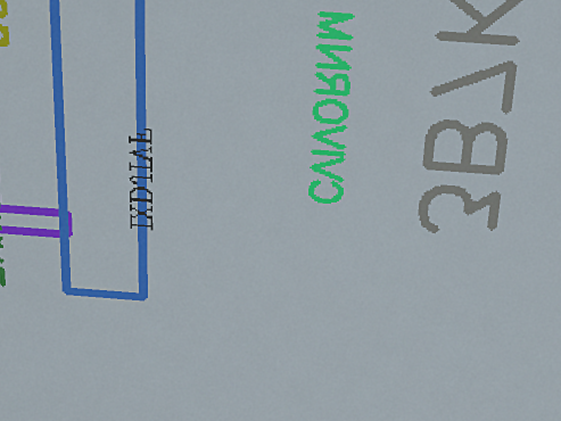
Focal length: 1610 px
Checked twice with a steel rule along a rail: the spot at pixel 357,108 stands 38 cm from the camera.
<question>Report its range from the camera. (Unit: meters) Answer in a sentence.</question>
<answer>The spot at pixel 357,108 has a depth from the camera of 0.38 m.</answer>
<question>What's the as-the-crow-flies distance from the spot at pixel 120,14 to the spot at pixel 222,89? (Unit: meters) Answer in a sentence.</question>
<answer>As the crow flies, the spot at pixel 120,14 to the spot at pixel 222,89 is 0.03 m.</answer>
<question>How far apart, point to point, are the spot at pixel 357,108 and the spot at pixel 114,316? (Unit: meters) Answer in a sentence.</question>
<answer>A string stretched from the spot at pixel 357,108 to the spot at pixel 114,316 would measure 0.088 m.</answer>
